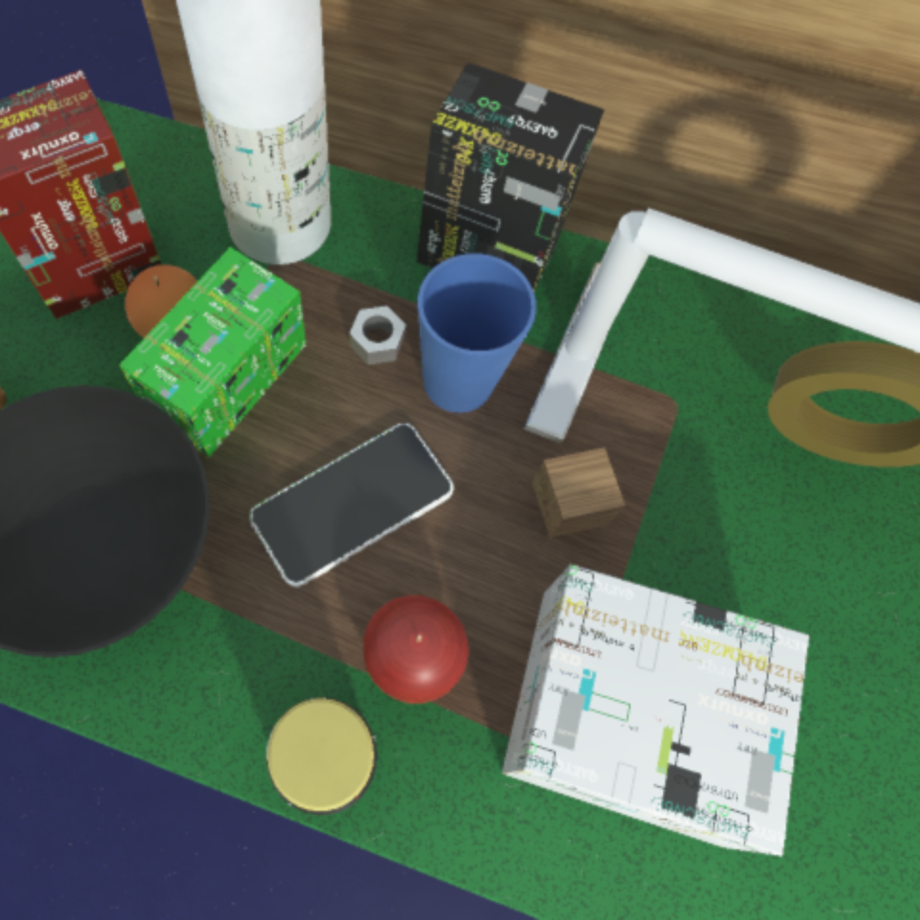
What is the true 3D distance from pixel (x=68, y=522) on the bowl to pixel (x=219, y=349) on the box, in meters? That's roughly 0.173 meters.
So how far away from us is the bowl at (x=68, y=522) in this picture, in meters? About 0.625 meters from the camera.
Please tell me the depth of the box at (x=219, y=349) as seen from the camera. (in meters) About 0.59 meters from the camera.
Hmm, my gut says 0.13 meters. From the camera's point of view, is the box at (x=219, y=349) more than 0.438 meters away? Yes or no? Yes.
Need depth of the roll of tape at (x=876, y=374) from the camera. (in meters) 0.509 meters from the camera.
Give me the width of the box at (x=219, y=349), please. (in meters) Around 0.124 meters across.
